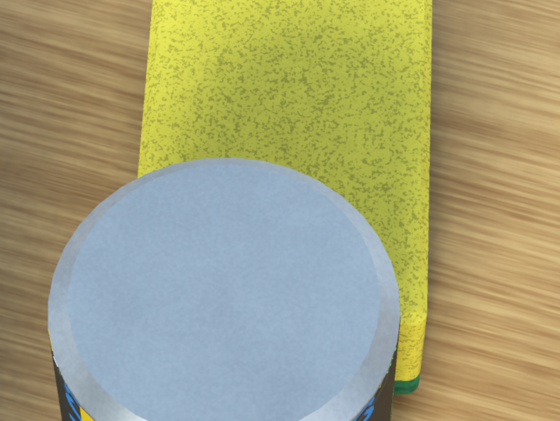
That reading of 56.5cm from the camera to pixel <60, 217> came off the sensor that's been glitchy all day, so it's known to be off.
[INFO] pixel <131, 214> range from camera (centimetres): 48.5
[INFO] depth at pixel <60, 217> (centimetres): 62.7
